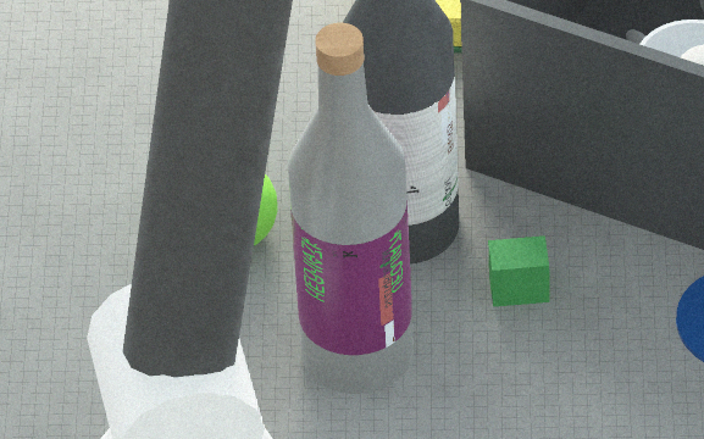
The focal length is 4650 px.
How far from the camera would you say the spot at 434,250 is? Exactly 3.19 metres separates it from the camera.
3.19 metres
